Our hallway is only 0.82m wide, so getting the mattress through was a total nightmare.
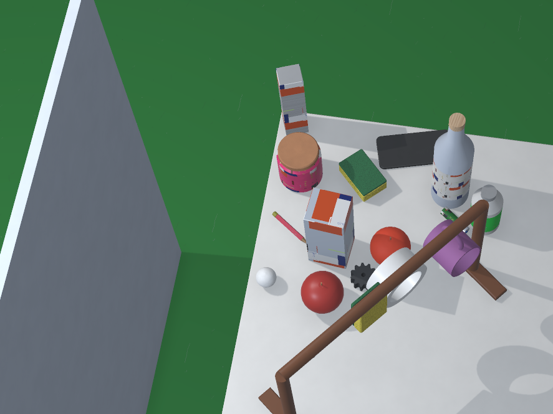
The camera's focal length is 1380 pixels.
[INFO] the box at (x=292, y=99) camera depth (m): 2.68
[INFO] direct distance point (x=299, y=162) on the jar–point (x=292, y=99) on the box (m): 0.12
